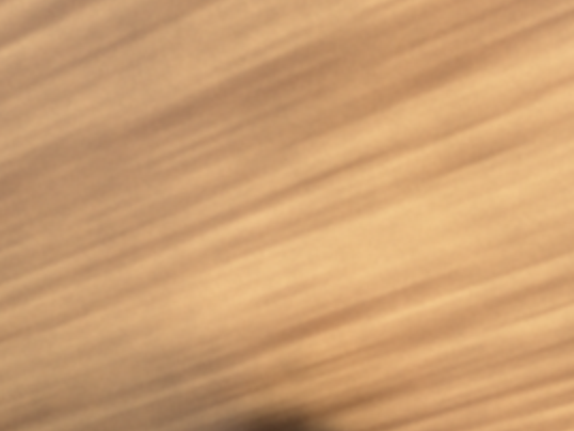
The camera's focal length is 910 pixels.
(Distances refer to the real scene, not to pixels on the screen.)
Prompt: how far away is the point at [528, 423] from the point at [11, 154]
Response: About 10.9 cm

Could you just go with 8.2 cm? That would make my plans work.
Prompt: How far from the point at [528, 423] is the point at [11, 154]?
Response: About 10.9 cm

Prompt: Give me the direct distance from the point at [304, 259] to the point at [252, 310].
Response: About 1.6 cm

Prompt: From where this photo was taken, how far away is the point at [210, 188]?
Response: About 15.5 cm

